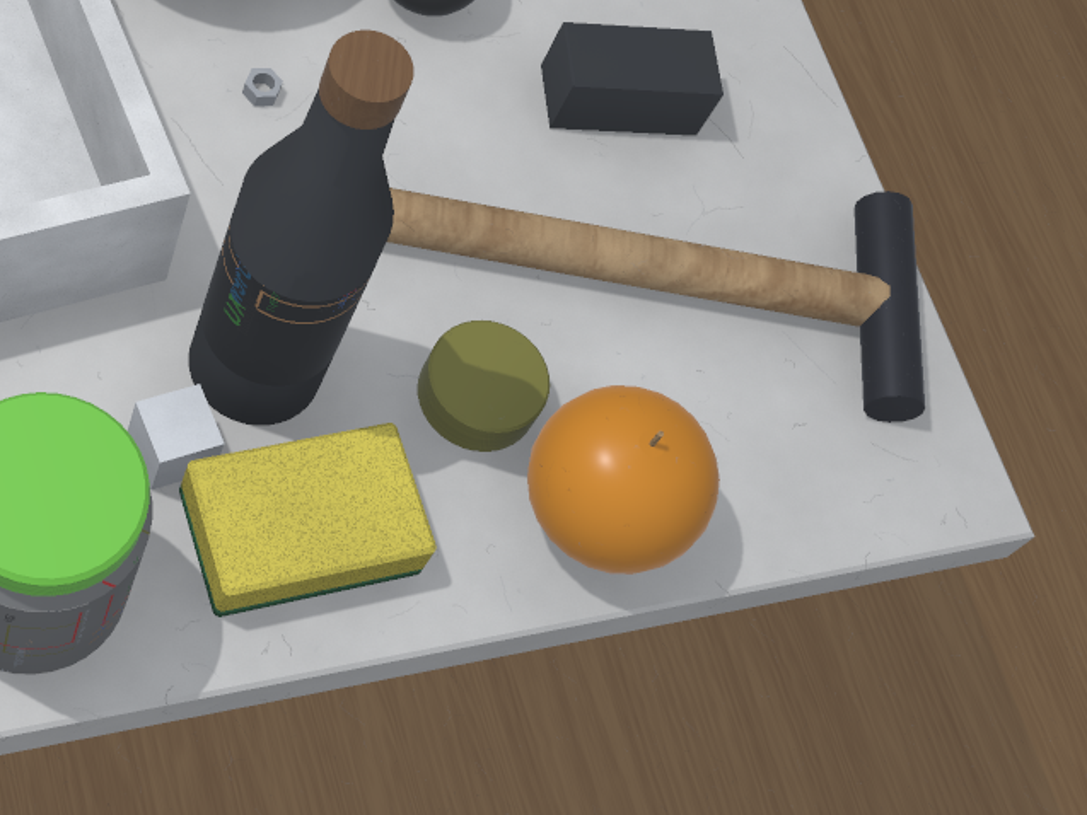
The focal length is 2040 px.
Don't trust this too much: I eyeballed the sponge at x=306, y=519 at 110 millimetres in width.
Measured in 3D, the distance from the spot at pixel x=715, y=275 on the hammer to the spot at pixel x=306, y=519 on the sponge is 238 millimetres.
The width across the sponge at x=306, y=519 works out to 65 millimetres.
